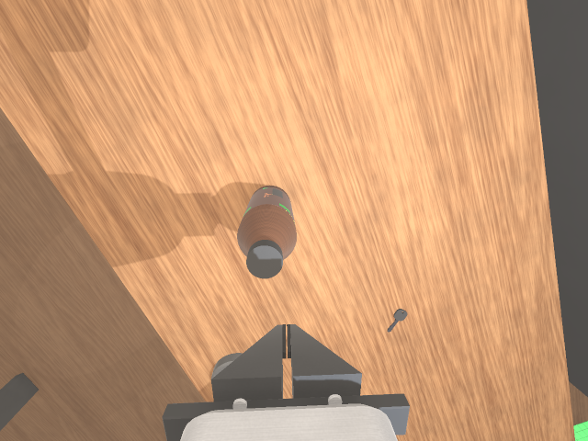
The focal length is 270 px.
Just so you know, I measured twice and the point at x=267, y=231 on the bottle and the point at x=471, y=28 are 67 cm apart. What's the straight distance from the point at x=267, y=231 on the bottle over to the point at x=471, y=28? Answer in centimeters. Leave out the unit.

67

